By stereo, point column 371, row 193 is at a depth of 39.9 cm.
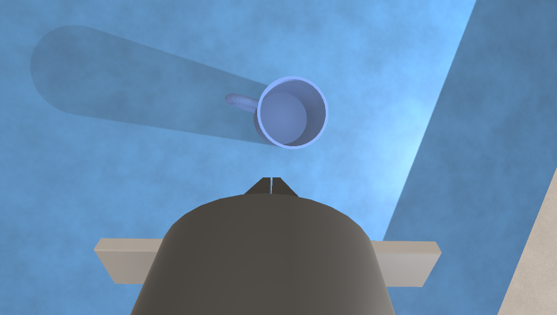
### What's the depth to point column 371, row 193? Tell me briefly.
39.9 cm, going by the figure you gave.

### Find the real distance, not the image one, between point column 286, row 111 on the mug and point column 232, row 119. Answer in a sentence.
It comes to 7.4 cm.

